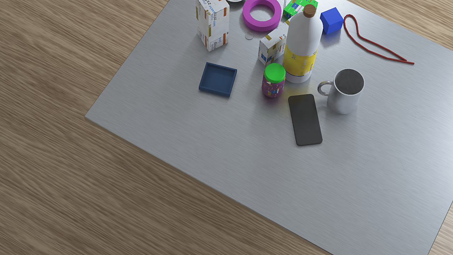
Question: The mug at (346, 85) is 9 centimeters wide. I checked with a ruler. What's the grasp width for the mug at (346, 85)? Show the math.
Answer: Physical span ≈ 9.0 cm (as stated)
No estimate is needed, so the answer is 9.0 cm.
